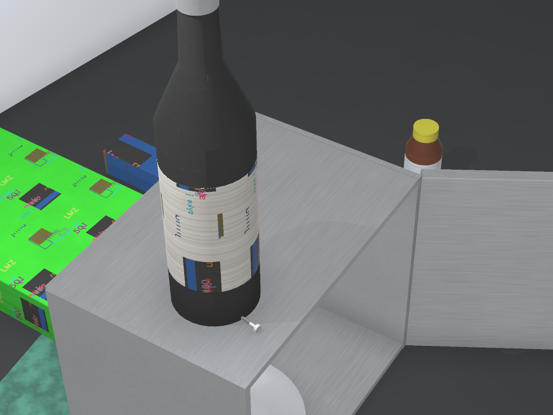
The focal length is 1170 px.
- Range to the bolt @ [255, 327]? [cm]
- I'd estimate 95 cm.
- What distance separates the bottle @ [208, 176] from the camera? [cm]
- The depth is 85.3 cm.
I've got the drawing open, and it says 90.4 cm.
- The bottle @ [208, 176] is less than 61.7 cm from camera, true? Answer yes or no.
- no
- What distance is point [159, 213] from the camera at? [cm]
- It's 112.8 cm away.
